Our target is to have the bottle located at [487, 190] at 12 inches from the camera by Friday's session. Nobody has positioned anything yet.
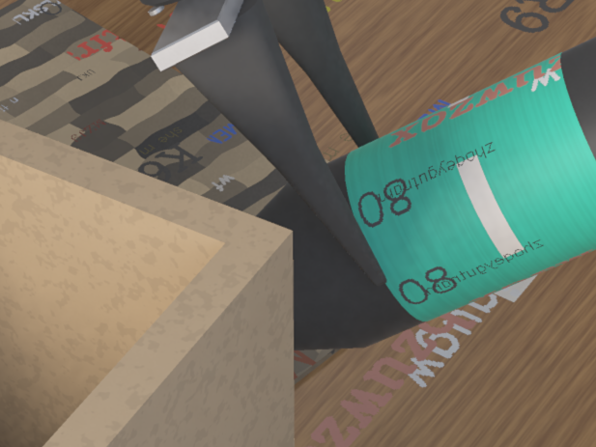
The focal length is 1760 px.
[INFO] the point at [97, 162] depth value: 18 inches
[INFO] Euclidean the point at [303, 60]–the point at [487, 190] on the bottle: 3 inches
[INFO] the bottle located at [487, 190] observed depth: 21 inches
